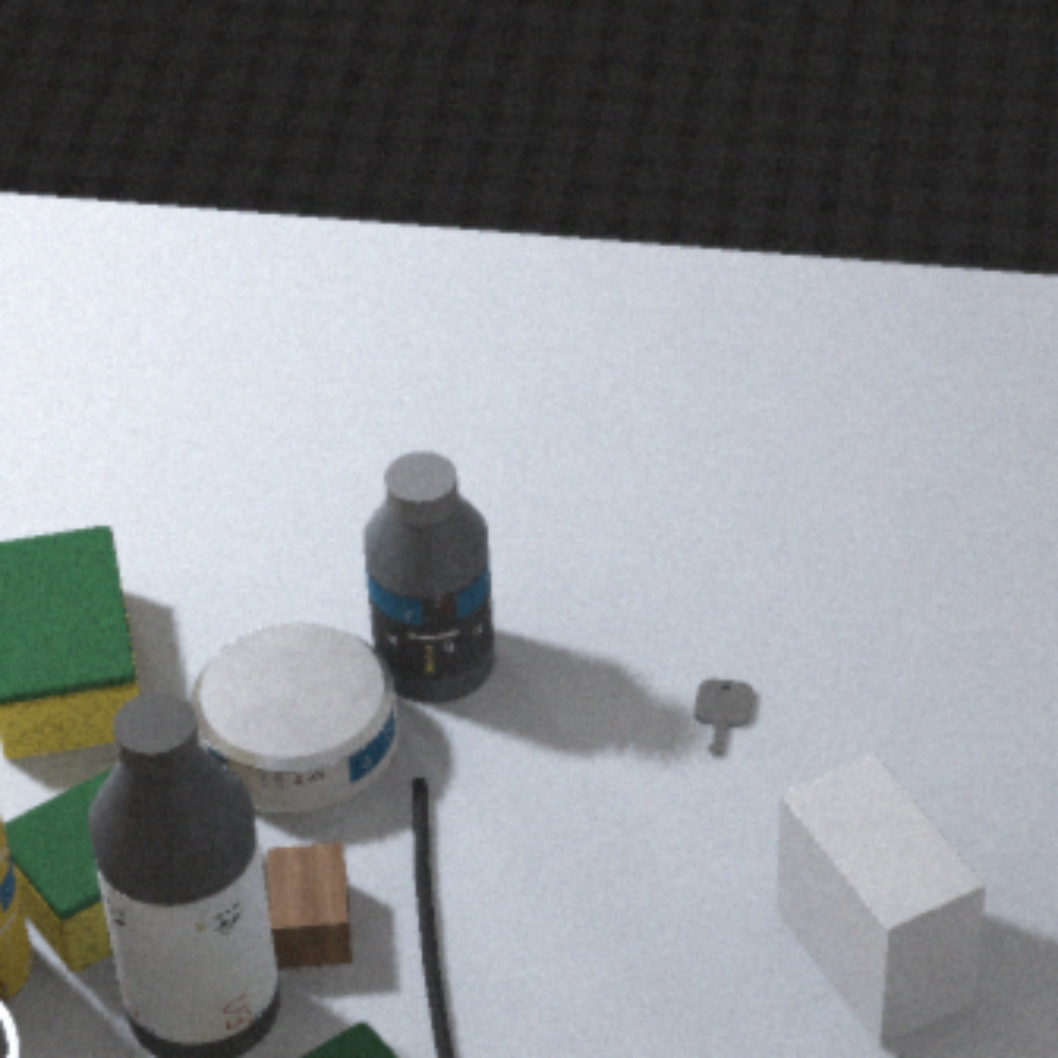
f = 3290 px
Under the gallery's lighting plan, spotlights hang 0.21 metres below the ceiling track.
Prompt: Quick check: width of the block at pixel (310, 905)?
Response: ~0.03 metres.

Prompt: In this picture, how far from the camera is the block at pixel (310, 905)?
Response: ~1.31 metres.

